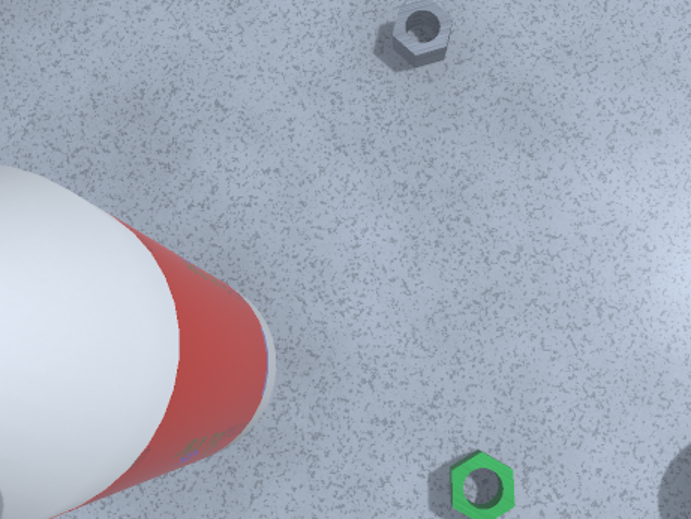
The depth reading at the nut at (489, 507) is 0.215 meters.
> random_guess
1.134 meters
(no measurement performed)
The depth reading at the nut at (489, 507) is 0.215 meters.
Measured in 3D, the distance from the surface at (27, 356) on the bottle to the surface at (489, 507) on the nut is 0.161 meters.
